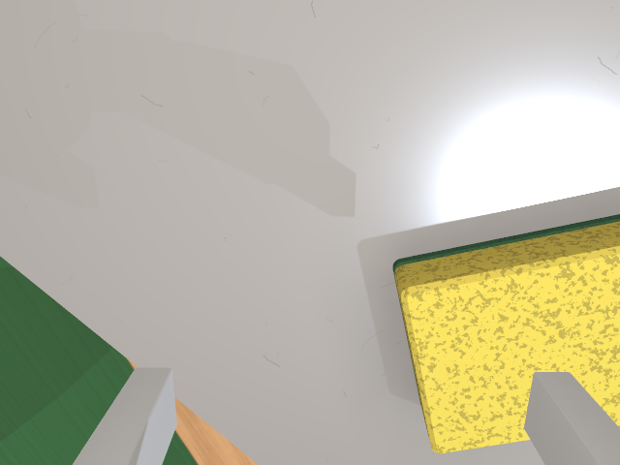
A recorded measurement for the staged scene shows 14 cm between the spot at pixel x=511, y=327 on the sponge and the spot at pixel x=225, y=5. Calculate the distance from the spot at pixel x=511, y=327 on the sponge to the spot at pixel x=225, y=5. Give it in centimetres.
14
